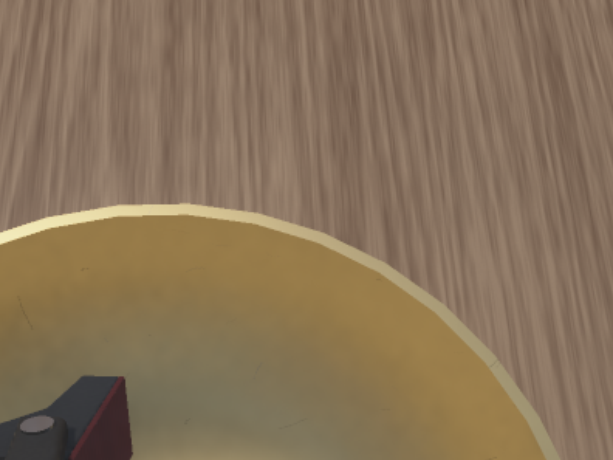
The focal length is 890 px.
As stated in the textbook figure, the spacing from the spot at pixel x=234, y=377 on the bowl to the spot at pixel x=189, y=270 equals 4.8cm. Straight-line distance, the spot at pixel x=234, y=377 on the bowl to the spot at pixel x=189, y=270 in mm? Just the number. 48
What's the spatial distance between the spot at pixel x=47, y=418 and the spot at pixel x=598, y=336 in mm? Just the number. 263
